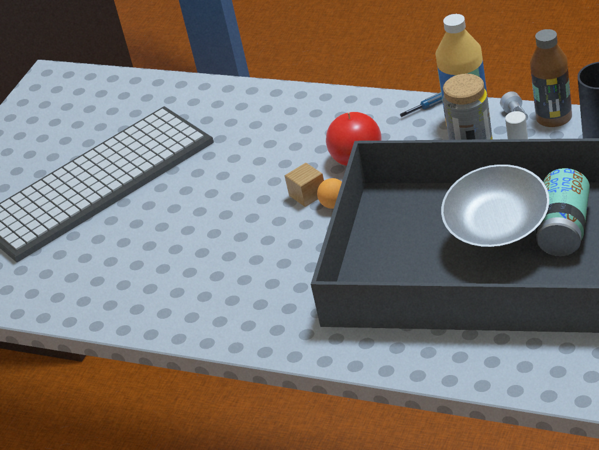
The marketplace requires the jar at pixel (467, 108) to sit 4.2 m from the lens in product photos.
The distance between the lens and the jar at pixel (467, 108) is 2.3 m.
